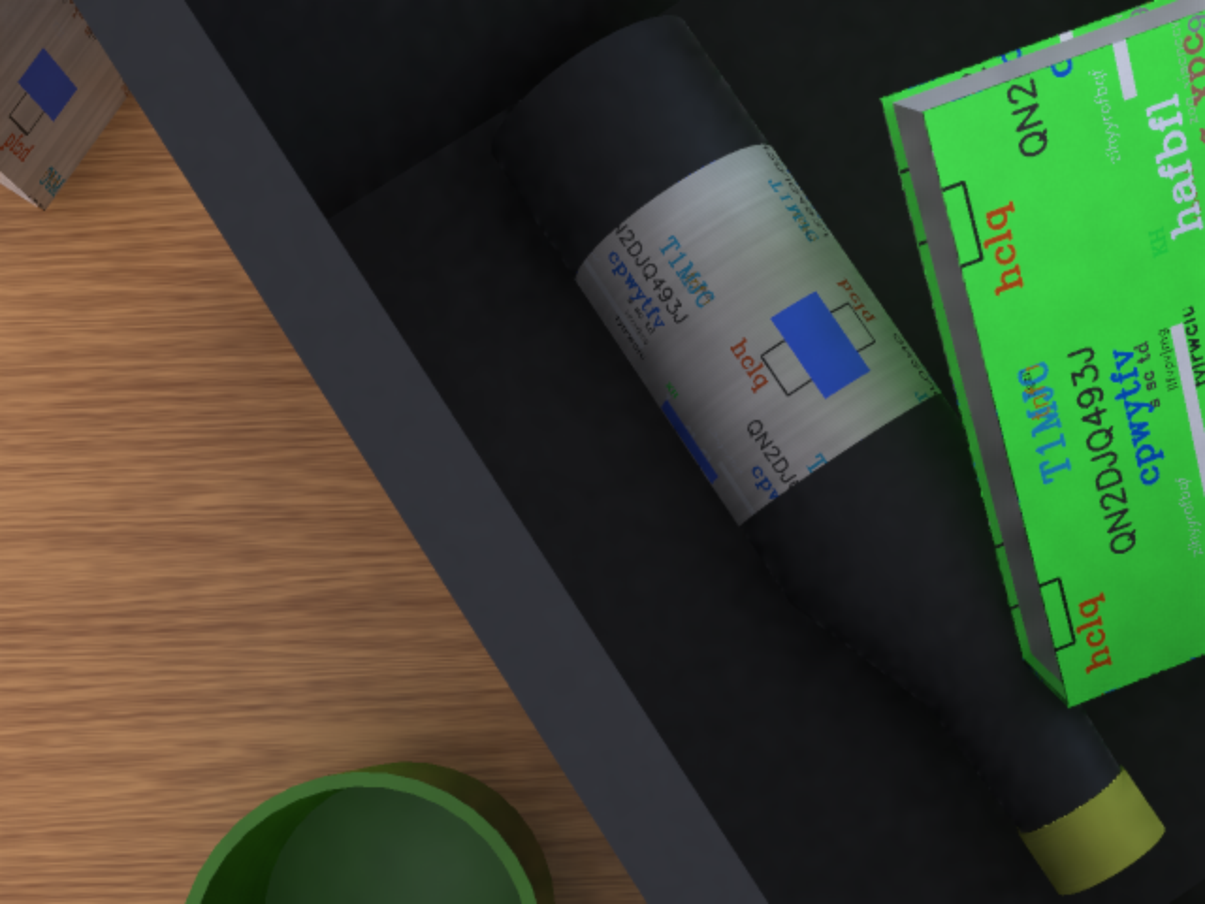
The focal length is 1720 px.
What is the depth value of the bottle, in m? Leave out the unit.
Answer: 0.402
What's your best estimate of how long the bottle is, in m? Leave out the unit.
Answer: 0.231
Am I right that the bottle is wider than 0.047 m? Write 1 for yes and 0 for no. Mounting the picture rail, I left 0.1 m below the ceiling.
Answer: 1
